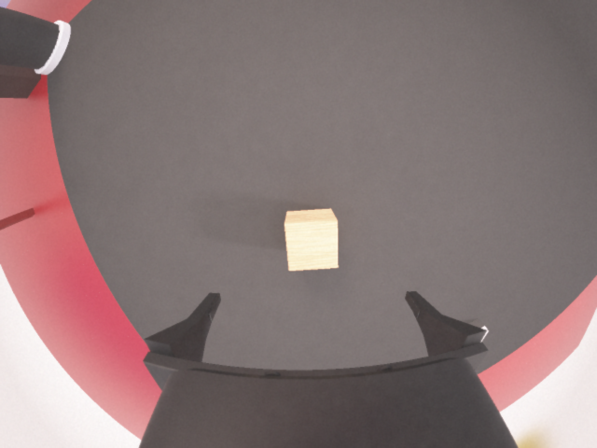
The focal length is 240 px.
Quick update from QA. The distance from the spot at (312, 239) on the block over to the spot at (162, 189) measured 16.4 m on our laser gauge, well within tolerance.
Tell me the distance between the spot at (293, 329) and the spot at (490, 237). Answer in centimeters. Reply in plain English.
They're about 27.8cm apart.
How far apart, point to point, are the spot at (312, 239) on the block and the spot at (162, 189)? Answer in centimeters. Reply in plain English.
It looks closer to 16.4cm, so I'd double-check that 16.4 m.
